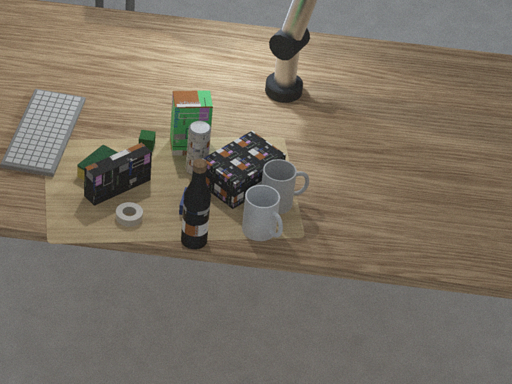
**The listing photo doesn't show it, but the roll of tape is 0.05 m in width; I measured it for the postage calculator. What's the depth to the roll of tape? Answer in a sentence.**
It's 3.01 m away.

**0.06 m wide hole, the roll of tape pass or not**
yes

